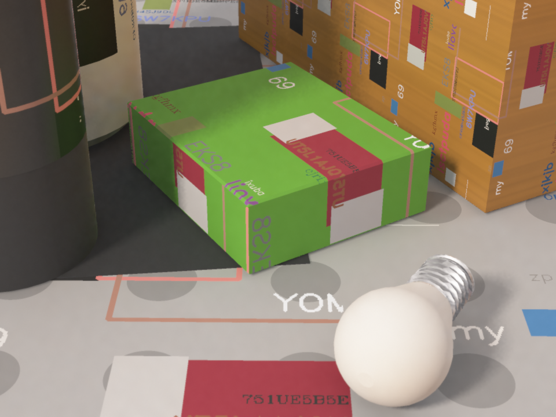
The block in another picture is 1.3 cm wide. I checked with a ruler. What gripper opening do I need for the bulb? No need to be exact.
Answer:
~3 cm.
